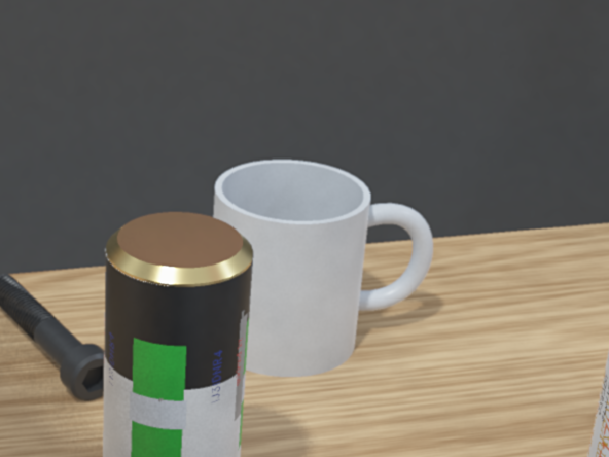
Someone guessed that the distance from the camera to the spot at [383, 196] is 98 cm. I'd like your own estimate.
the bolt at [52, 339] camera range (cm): 64.7
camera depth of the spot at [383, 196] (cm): 95.9
